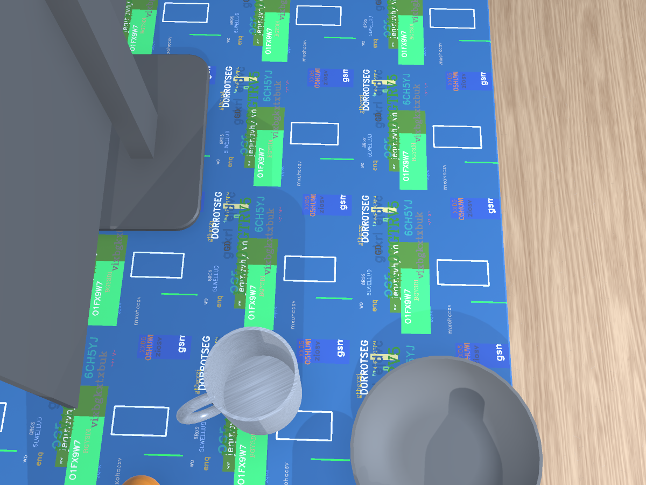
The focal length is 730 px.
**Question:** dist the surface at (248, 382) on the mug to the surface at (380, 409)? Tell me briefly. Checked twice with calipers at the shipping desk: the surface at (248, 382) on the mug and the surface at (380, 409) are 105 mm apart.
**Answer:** Straight line: 105 mm.

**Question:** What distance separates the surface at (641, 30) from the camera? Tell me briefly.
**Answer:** The depth is 1365 mm.

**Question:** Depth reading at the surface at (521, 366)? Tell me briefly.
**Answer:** That's 1146 mm.

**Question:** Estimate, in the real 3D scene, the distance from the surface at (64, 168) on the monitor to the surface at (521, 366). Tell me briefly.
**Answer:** 859 mm

